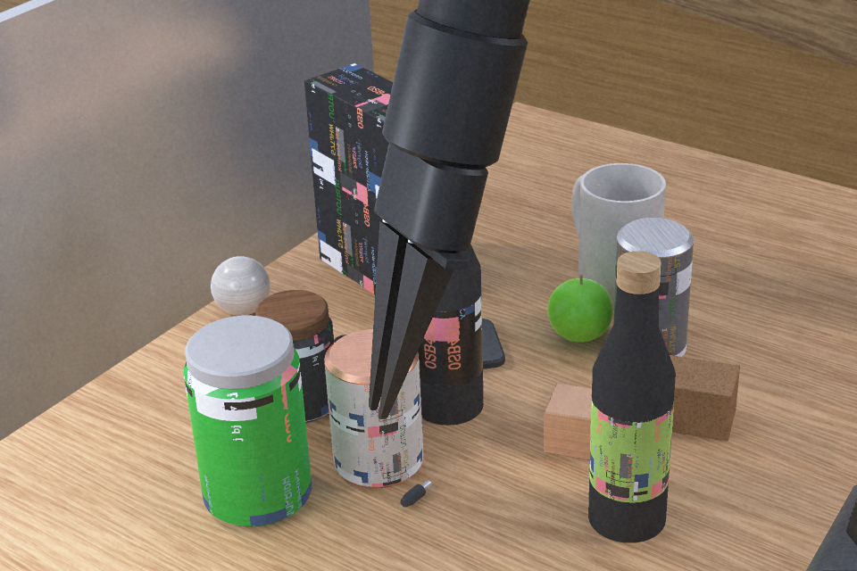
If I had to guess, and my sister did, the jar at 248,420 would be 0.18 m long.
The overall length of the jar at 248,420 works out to 0.163 m.
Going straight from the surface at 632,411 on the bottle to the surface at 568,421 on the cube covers 0.142 m.
